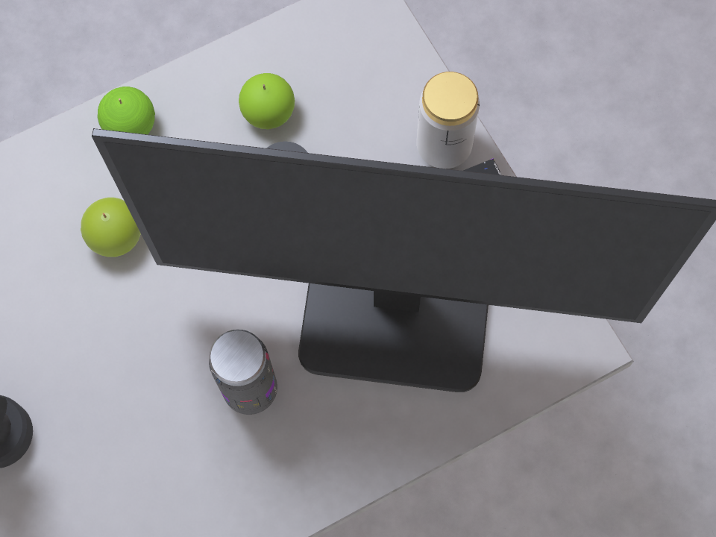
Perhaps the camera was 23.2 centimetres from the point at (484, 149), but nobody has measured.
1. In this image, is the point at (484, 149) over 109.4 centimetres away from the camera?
yes
